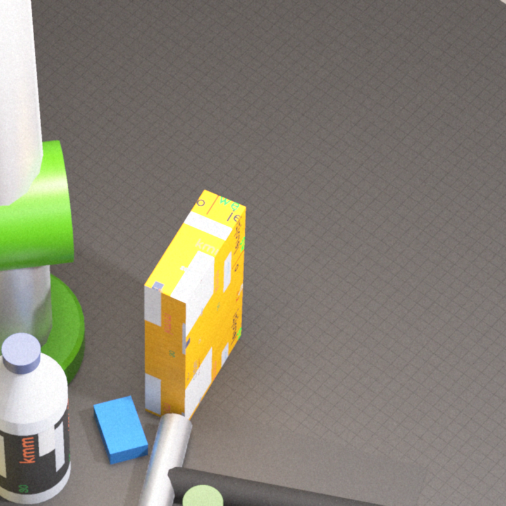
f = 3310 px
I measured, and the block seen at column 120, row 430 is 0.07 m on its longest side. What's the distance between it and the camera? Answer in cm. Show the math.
Actual size = 7.0 cm (from the question)
Edge pixels: (111, 401), (130, 458)
Size in the image = √((130 - 111)² + (458 - 401)²) = 60 px
Depth = focal length · actual size / size in the image = 3310 · 7.0 / 60 = 386.2 cm
